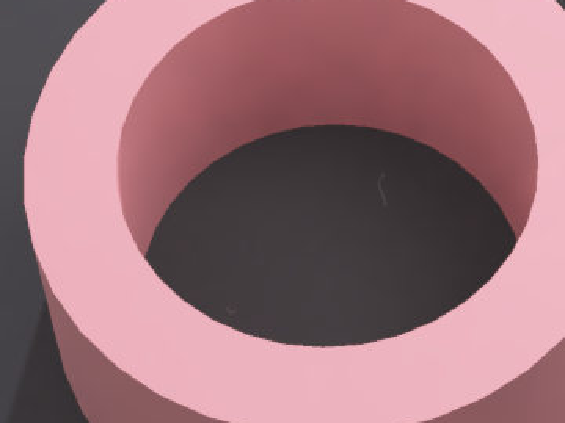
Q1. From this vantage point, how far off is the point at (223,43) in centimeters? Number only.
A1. 47.5

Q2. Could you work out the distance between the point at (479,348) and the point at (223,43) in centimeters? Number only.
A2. 8.5

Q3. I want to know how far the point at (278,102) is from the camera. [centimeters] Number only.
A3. 50

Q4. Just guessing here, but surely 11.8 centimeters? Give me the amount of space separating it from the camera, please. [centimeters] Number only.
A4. 50

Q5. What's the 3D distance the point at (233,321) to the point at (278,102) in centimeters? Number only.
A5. 4.6

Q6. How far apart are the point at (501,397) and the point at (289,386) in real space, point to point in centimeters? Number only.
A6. 3.6

